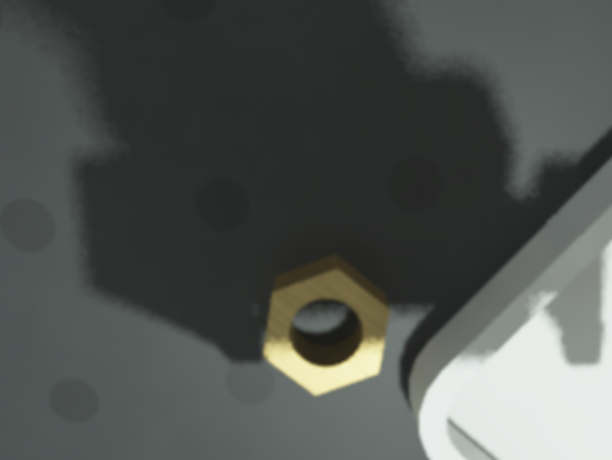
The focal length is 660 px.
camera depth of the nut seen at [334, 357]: 0.187 m
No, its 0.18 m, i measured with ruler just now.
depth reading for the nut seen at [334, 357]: 0.18 m
